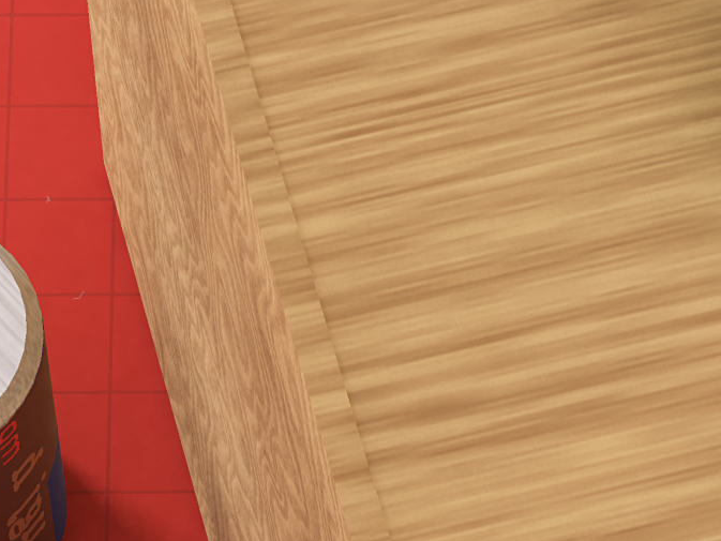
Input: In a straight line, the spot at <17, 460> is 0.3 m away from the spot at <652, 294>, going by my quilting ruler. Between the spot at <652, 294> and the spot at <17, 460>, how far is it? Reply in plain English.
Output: Between the spot at <17, 460> and the spot at <652, 294>, the distance is 0.3 m.
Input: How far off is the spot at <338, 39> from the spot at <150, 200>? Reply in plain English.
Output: The Euclidean distance from the spot at <150, 200> to the spot at <338, 39> measures 0.24 m.
